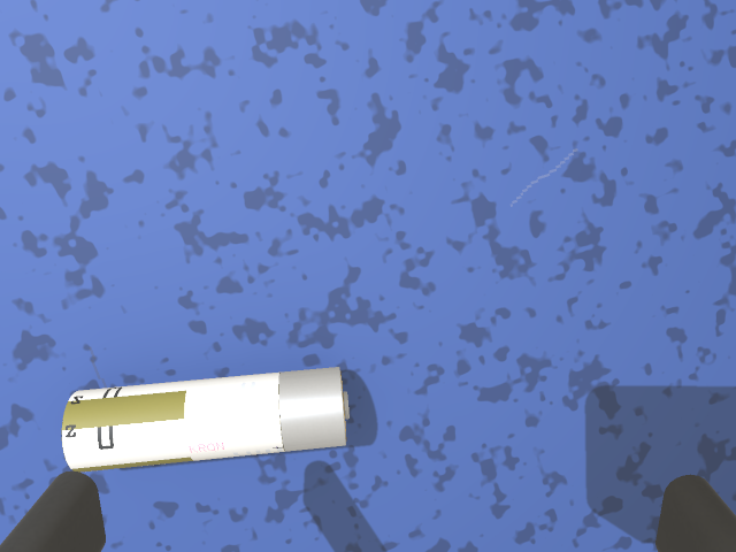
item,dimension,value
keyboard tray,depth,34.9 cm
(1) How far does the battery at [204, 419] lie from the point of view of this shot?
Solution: 14.8 cm
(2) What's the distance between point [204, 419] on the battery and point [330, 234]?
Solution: 5.9 cm
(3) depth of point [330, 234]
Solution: 16.4 cm
